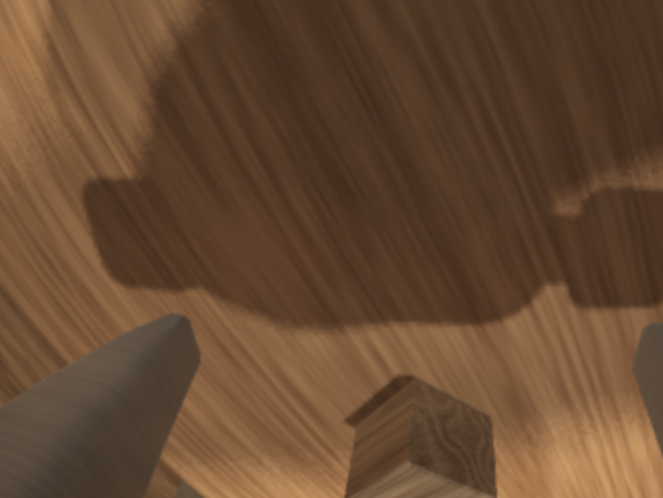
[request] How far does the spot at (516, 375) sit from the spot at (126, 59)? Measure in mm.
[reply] 136
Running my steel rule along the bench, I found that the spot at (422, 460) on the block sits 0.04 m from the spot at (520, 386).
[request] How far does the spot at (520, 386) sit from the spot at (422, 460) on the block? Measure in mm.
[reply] 40
